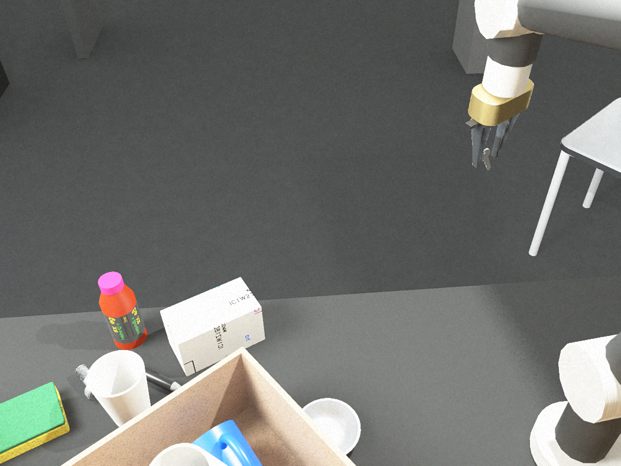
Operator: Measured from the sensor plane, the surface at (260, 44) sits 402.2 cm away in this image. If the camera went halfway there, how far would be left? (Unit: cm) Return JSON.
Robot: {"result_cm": 201.1}
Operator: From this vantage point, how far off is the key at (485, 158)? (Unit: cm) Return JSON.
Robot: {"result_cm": 102.9}
